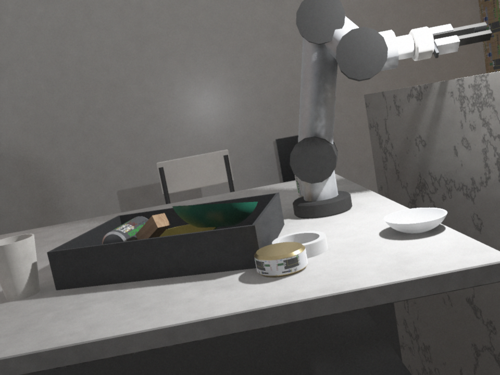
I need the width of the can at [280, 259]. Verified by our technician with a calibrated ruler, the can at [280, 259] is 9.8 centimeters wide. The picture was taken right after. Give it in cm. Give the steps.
Real size = 9.8 cm (from the question)
There's nothing to calculate: the width is 9.8 cm.
